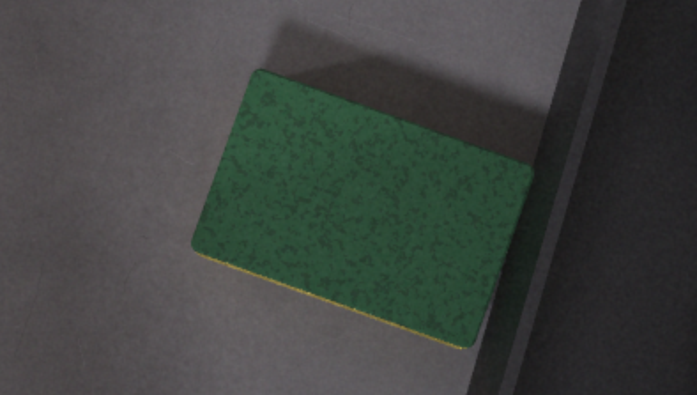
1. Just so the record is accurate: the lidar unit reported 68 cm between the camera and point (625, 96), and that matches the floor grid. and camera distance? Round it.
68 cm
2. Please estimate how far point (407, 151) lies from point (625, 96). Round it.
7 cm
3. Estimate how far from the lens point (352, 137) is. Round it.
65 cm
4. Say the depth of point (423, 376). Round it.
68 cm
